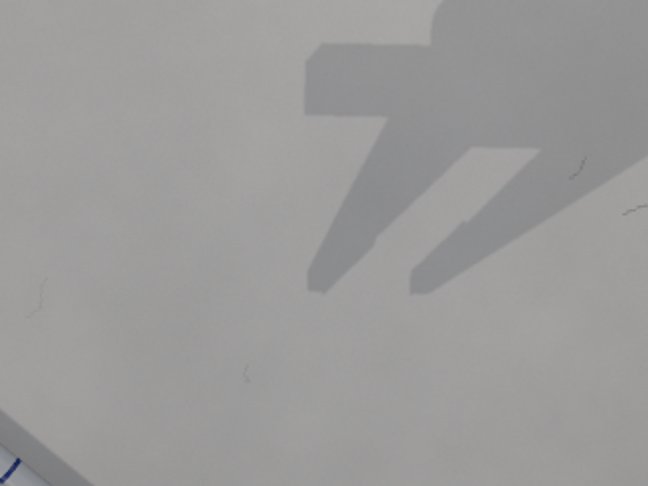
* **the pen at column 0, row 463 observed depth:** 182 mm.
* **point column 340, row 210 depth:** 195 mm.
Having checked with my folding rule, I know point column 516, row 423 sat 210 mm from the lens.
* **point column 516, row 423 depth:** 210 mm.
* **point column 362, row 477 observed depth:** 206 mm.
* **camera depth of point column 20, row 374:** 187 mm.
